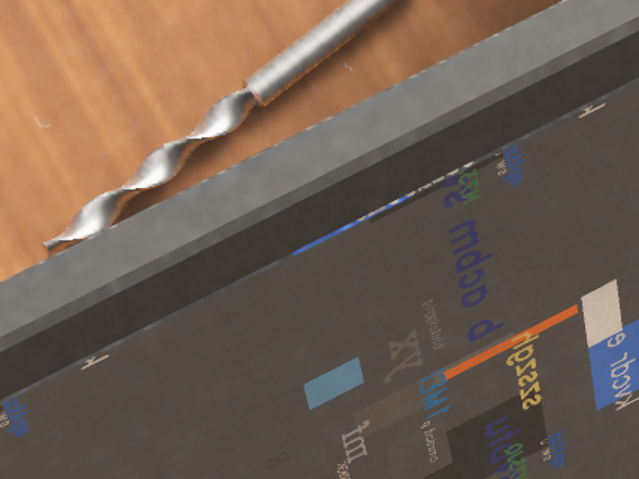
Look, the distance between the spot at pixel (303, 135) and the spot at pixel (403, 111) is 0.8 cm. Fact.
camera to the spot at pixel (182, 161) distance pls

46.1 cm.

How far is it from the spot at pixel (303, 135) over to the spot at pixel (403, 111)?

0.8 cm.

